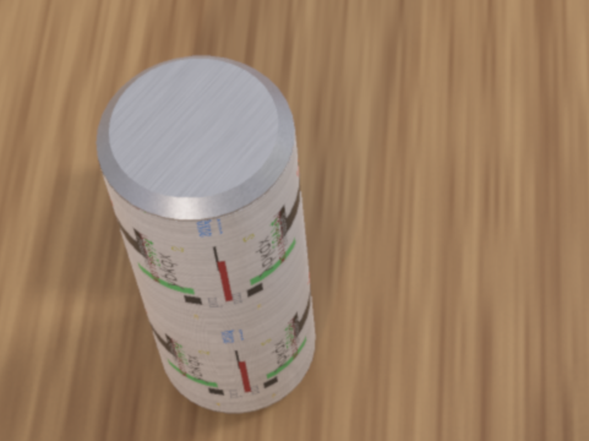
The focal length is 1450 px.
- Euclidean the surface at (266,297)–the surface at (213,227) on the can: 1.9 inches
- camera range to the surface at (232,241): 15.4 inches
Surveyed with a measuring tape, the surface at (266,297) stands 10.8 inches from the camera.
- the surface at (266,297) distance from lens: 10.8 inches
